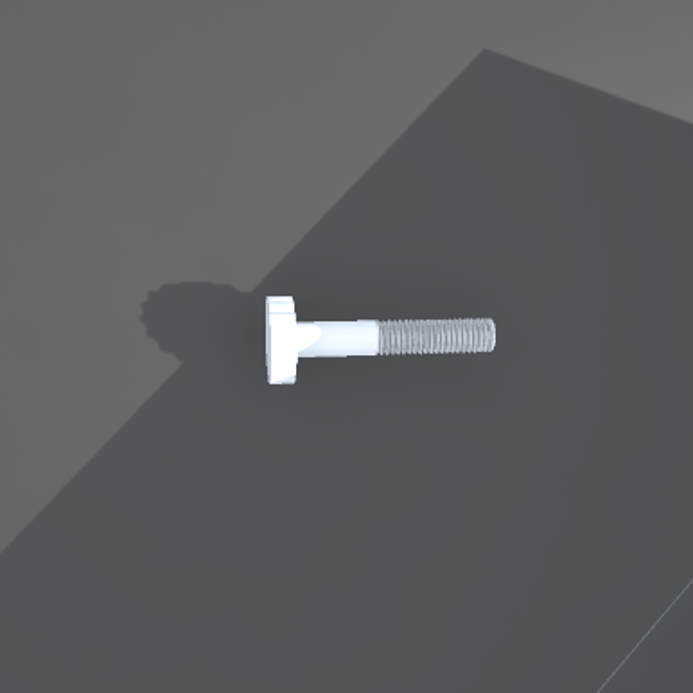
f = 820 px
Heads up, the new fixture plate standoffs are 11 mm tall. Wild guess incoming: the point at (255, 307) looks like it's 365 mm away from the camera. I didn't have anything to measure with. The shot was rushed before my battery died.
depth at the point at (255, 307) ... 285 mm
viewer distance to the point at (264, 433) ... 286 mm
